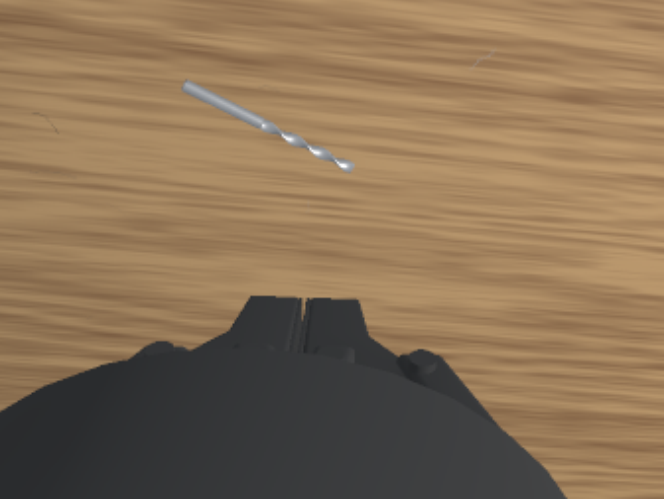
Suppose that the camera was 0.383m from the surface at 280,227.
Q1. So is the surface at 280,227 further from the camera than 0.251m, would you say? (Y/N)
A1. Y.

